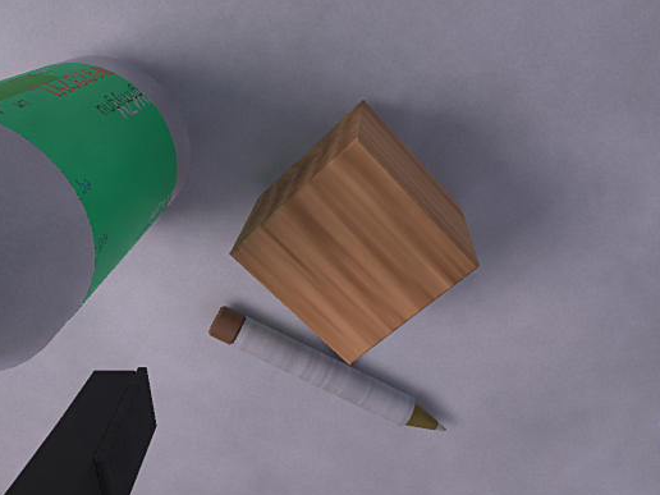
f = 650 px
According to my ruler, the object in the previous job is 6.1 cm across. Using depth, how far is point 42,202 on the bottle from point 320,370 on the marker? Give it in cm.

12.4 cm

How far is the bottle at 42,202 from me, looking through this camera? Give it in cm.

12.1 cm

